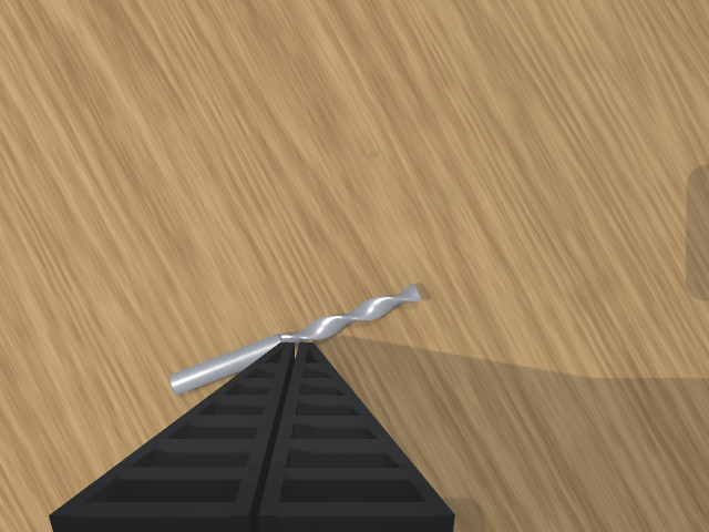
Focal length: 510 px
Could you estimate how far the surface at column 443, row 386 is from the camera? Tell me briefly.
I'd say 12.1 centimetres.
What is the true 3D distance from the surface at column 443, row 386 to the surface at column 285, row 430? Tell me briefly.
I'd say 5.6 centimetres.
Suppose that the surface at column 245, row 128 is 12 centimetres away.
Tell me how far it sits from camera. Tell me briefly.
12 centimetres, going by the figure you gave.
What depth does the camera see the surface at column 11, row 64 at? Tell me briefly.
The depth is 11.8 centimetres.
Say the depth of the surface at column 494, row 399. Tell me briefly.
12 centimetres from the camera.
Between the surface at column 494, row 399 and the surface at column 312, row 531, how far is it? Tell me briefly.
7.2 centimetres
